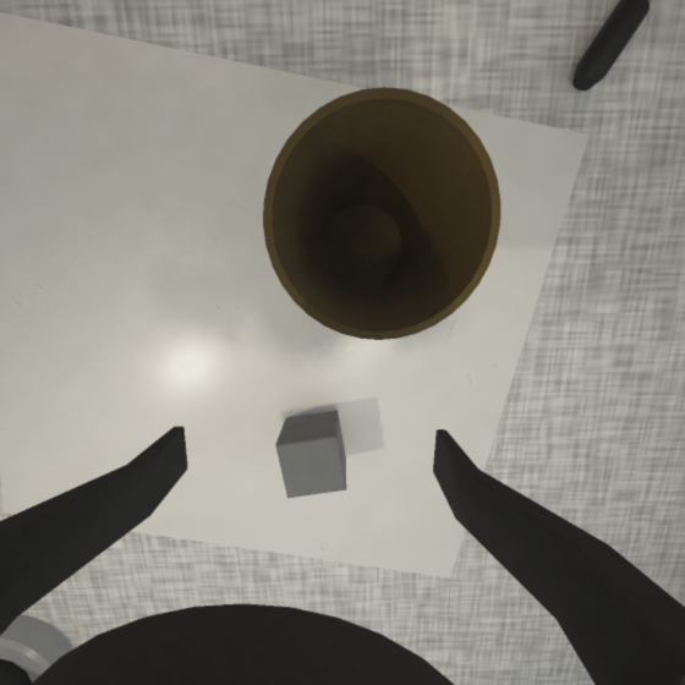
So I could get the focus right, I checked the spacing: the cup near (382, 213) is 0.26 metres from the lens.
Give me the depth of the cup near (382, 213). That's 0.26 metres.
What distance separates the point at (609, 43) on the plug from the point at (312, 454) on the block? 0.368 metres
